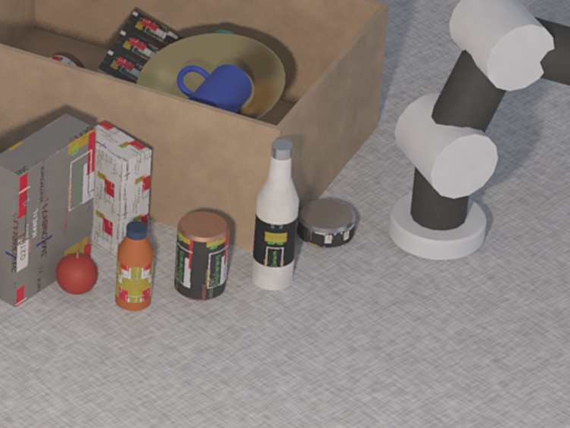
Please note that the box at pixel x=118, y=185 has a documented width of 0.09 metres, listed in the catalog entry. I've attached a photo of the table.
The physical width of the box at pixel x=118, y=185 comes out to 0.09 metres.
